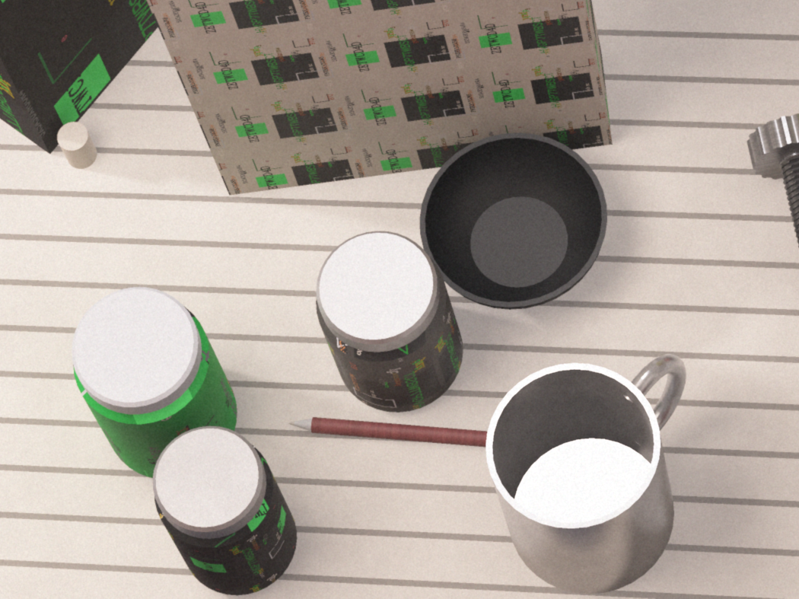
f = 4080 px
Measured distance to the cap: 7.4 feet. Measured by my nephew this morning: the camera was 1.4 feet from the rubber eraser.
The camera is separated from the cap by 7.4 feet.
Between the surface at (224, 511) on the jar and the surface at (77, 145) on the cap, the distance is 0.9 feet.
